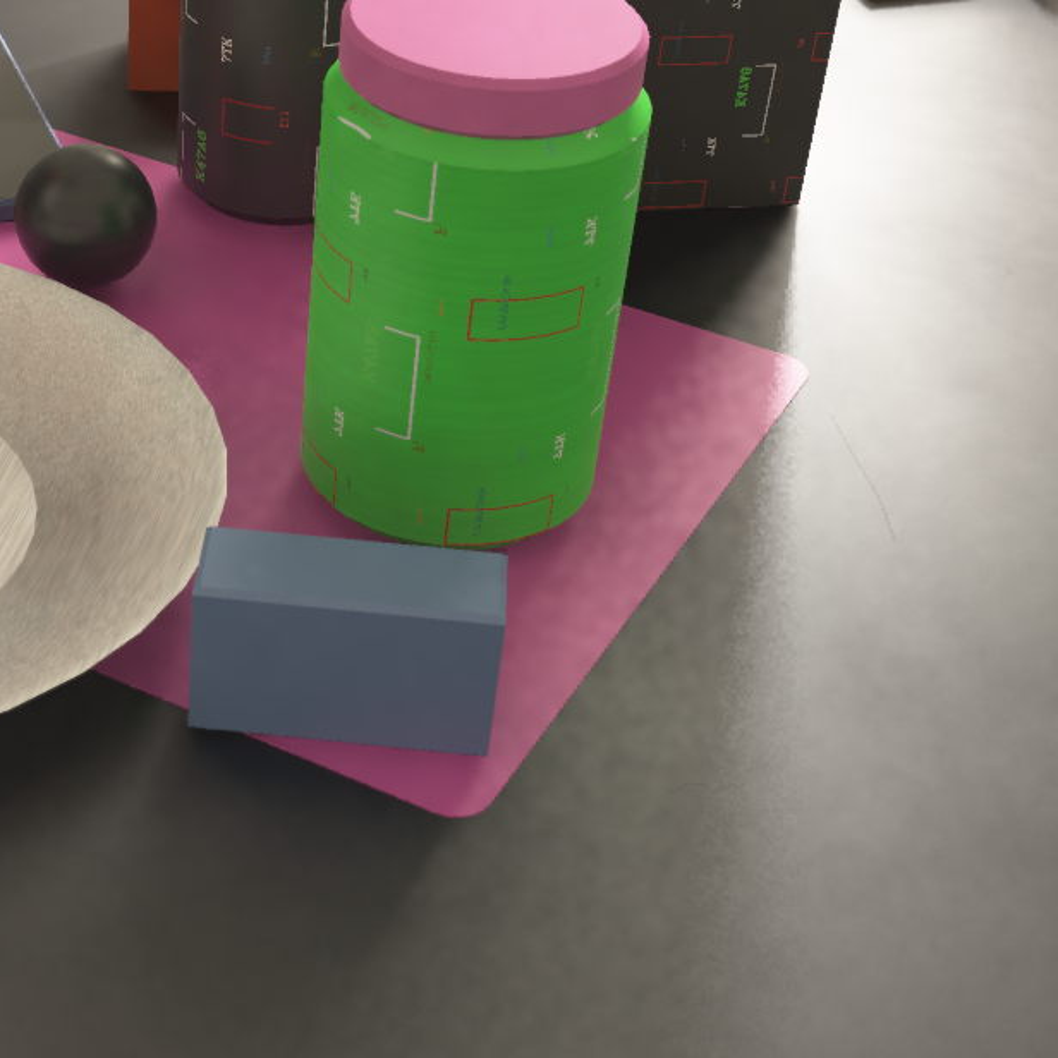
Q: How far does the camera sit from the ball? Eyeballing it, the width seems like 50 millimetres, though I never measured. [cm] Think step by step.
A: Physical size ≈ 4.1 cm
Opposite edges: (14, 215), (155, 215)
Size in pixels = 155 - 14 = 141 px
Focal length ≈ 2240 px
Distance = focal length × physical size / size in pixels = 2240 × 4.1 / 141 = 65.1 cm
